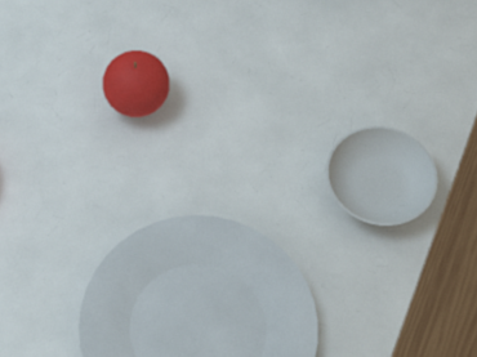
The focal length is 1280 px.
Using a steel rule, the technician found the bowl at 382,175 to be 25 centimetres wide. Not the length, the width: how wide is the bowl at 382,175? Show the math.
Real span ~ 25.0 cm, as given
There's nothing to calculate: the width is 25.0 cm.
